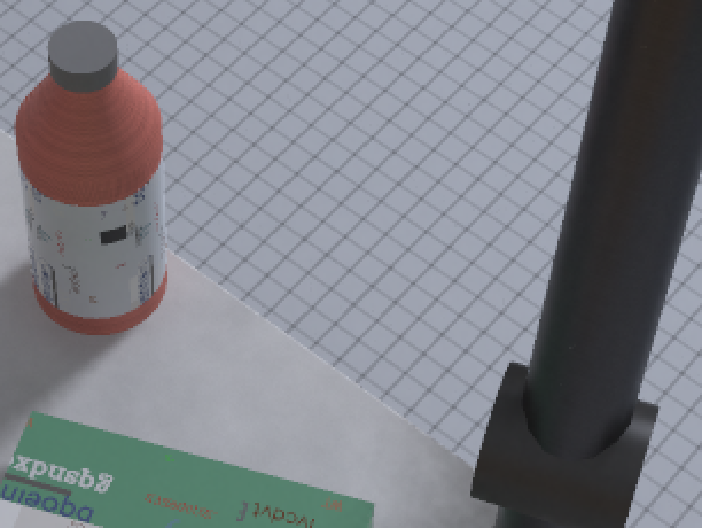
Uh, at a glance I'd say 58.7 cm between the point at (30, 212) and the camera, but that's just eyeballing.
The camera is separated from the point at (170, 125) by 228.5 cm.
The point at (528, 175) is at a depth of 226.9 cm.
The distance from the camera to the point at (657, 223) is 79.6 cm.
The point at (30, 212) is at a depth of 105.2 cm.
